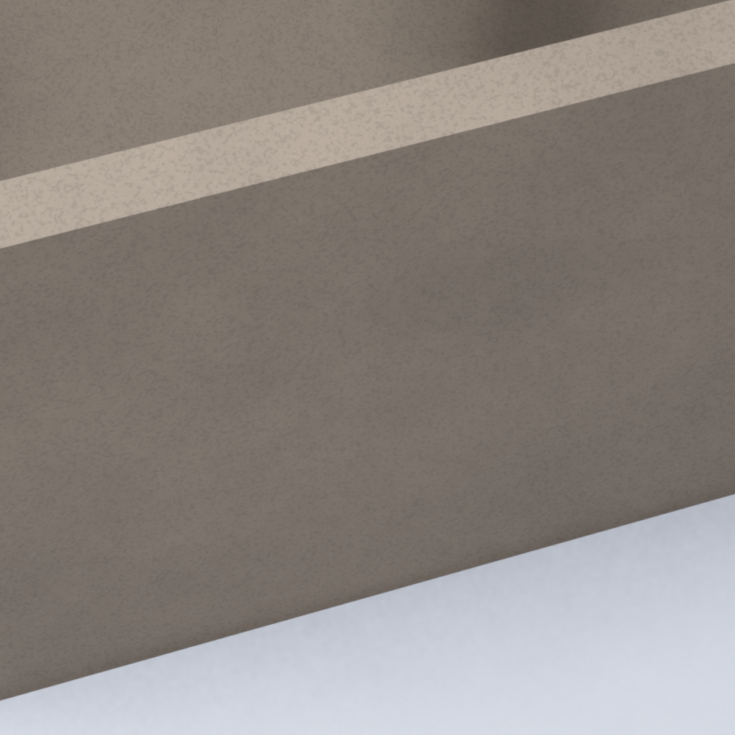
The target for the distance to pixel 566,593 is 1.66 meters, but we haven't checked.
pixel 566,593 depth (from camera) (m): 0.72
